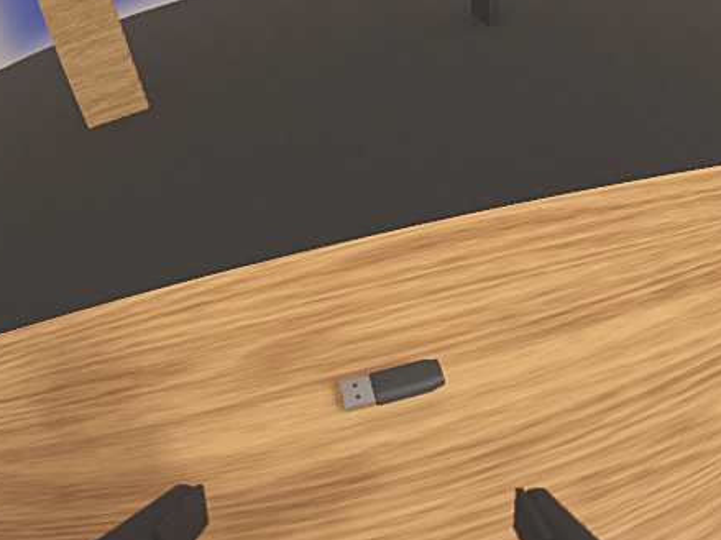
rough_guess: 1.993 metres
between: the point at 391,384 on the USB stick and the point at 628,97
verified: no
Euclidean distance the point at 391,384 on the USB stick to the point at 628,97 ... 2.018 metres.
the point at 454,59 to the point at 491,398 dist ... 2.124 metres.
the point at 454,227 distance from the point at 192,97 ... 2.128 metres.
